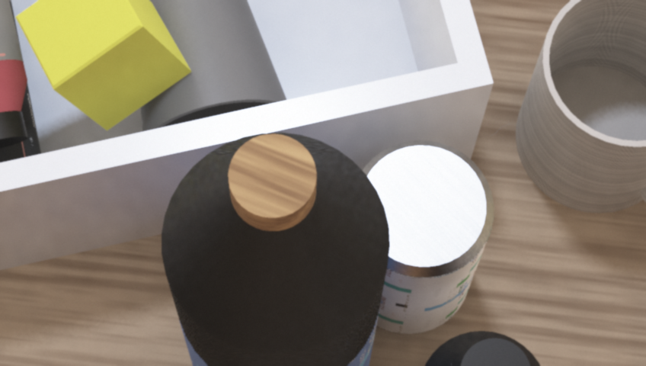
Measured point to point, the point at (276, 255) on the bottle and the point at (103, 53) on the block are 0.225 m apart.
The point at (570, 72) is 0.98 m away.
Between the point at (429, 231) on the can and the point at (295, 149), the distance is 0.216 m.
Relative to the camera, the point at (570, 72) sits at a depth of 0.98 m.
